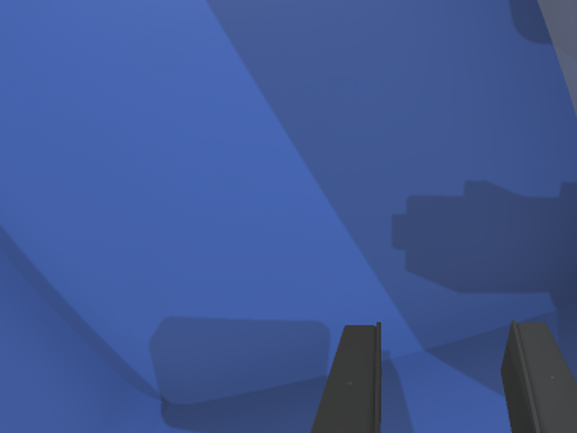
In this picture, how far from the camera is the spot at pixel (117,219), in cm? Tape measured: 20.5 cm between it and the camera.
20.5 centimetres.

